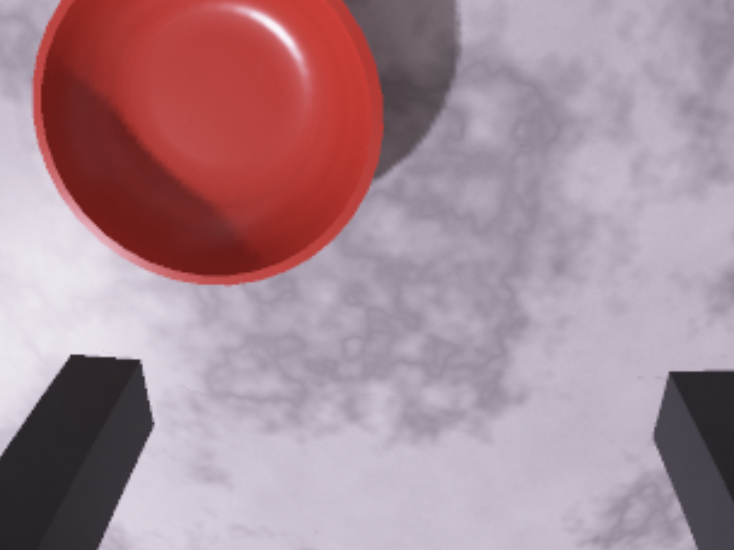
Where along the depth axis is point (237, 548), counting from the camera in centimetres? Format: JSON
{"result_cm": 28.6}
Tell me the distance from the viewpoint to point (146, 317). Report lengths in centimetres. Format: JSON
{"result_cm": 23.4}
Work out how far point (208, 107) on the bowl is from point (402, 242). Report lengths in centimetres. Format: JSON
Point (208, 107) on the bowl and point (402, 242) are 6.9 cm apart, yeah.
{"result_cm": 6.9}
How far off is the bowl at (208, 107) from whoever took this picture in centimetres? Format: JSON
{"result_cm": 19.4}
